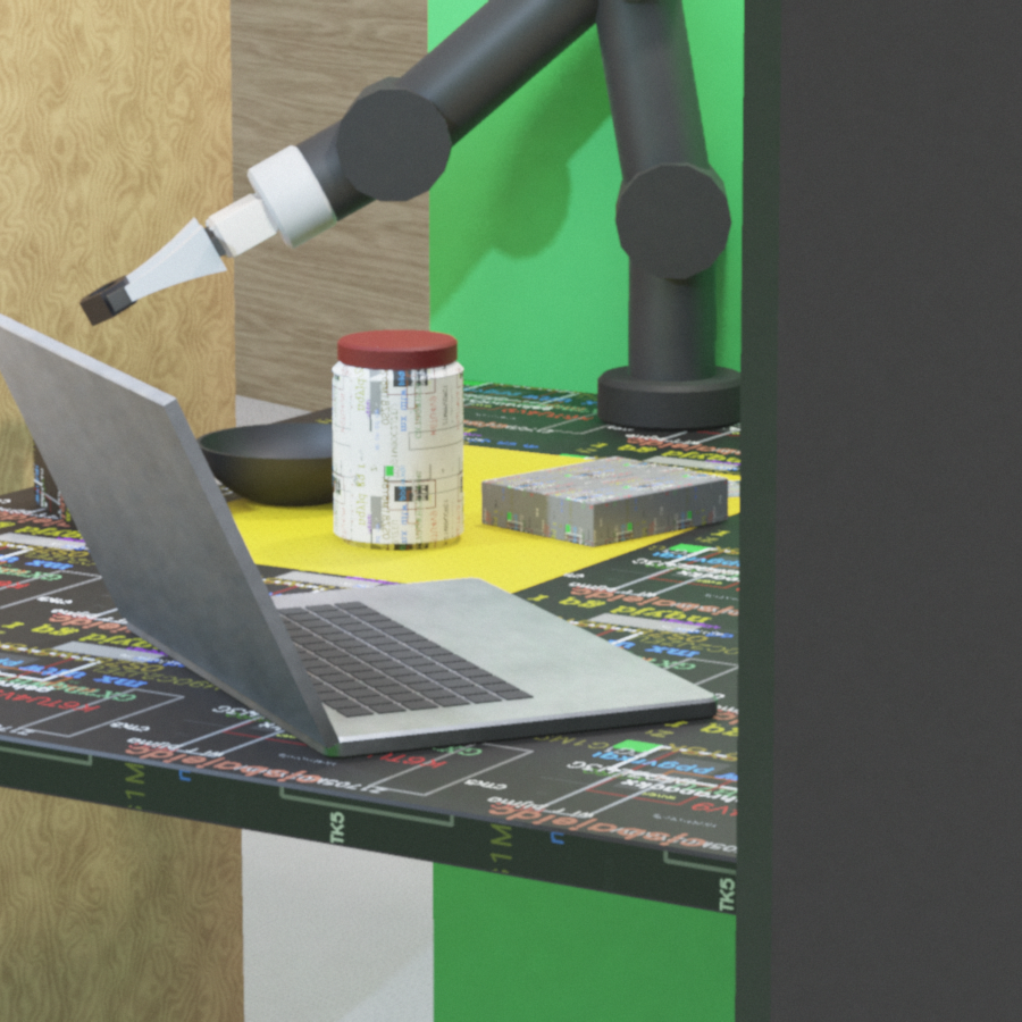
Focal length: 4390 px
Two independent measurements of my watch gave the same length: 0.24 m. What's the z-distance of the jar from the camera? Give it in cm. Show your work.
Real size ~ 14.6 cm
Edge pixels: (398, 329), (398, 550)
Apparent size = 550 - 329 = 221 px
Depth = focal length * real size / apparent size = 4390 * 14.6 / 221 = 290.0 cm
